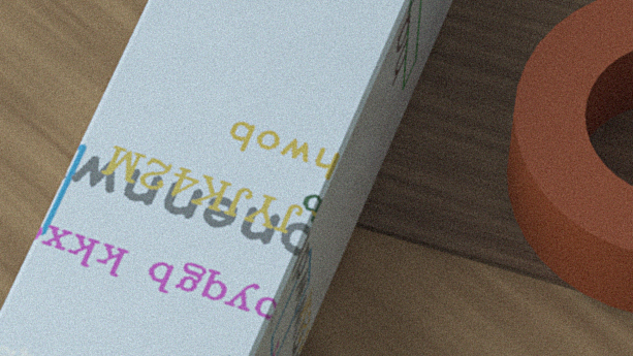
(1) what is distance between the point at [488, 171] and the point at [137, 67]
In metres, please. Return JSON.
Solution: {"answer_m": 0.072}
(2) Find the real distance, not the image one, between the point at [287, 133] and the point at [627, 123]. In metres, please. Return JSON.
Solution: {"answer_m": 0.078}
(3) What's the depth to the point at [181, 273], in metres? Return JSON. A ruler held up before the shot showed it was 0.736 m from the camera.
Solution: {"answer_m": 0.736}
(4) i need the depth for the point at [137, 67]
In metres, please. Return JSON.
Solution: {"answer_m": 0.757}
